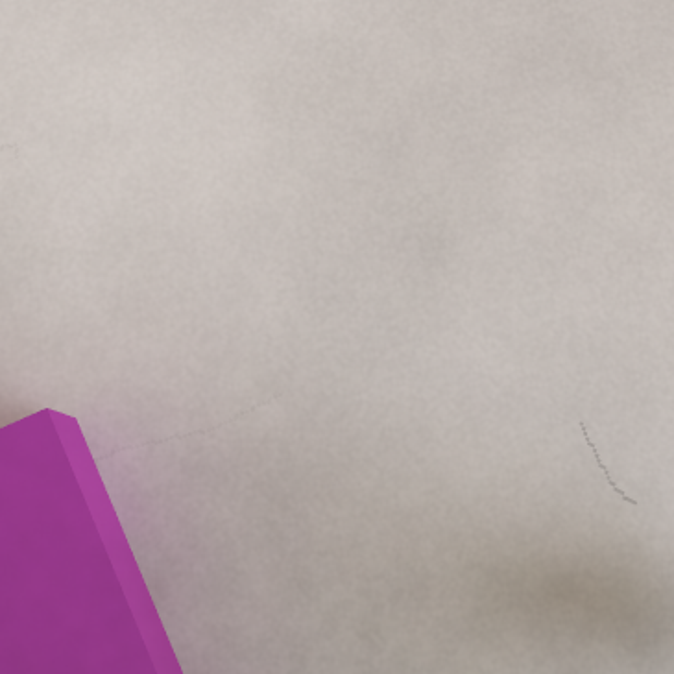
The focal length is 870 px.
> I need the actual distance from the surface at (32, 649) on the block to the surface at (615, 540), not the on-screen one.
6.5cm
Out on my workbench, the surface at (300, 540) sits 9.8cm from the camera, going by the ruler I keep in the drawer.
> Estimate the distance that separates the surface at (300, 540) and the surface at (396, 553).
1.1cm
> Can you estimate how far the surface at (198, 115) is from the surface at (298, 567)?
5.5cm
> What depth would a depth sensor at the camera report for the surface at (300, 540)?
9.8cm
